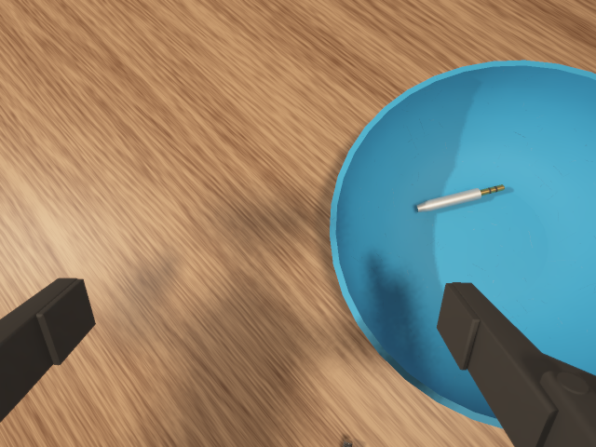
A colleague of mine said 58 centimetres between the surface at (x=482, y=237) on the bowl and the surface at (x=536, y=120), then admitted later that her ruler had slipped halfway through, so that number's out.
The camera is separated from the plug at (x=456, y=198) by 19 centimetres.
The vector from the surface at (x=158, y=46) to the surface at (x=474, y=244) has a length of 26 centimetres.
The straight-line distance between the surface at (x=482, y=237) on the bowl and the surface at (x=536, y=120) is 7 centimetres.
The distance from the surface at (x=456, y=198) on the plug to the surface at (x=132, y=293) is 21 centimetres.
